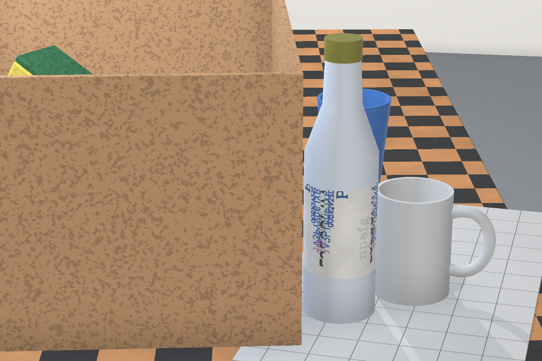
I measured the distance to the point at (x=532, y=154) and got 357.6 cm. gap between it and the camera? 357.6 cm
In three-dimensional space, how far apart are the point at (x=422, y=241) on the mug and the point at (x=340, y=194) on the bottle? 9.8 cm
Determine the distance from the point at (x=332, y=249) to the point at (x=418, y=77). 82.1 cm
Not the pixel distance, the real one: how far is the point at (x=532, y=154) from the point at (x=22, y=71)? 255.3 cm
